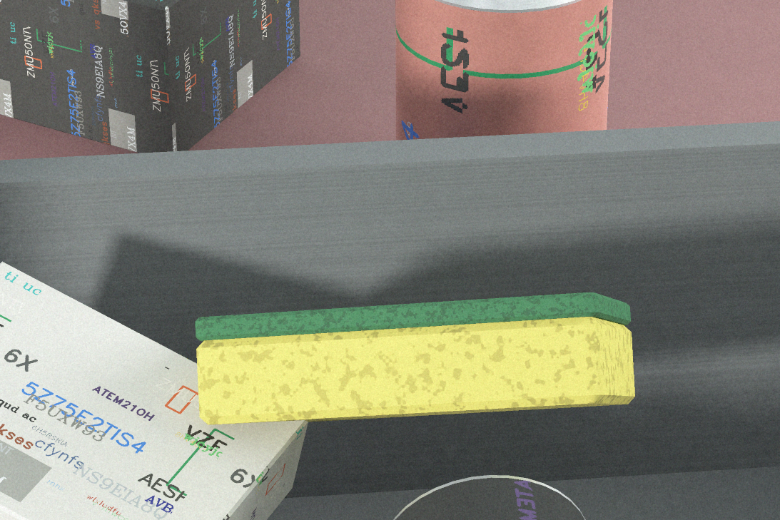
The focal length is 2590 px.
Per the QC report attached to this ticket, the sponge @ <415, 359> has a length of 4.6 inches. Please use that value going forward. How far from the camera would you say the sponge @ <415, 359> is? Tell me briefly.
The sponge @ <415, 359> is at a depth of 25.5 inches.
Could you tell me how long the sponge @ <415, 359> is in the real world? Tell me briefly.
The true length of the sponge @ <415, 359>, not its pixel size, is 4.6 inches.
